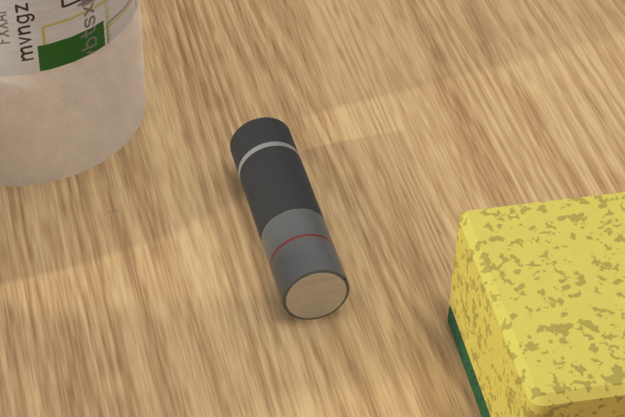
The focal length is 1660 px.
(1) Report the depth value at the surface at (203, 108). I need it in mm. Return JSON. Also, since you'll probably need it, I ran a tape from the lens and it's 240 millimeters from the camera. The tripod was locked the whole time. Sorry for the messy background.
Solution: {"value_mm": 240}
